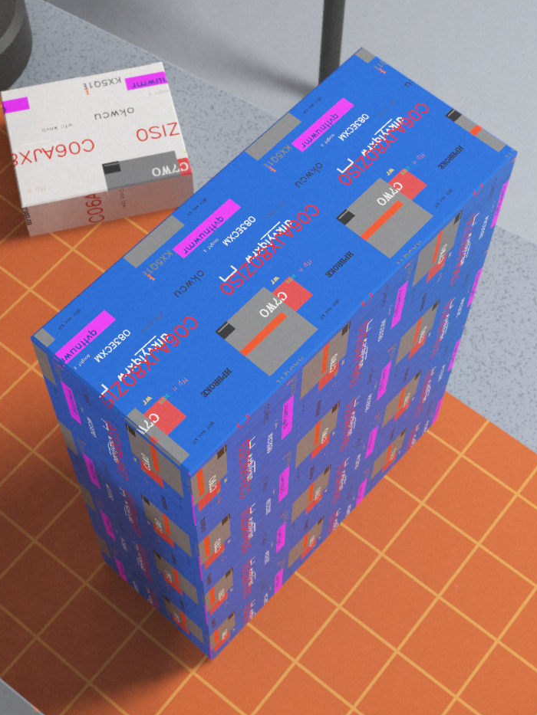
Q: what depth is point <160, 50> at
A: roughly 181.8 cm
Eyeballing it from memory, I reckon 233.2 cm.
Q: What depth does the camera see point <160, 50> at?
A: roughly 181.8 cm
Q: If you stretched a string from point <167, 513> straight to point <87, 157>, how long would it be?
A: roughly 27.7 cm
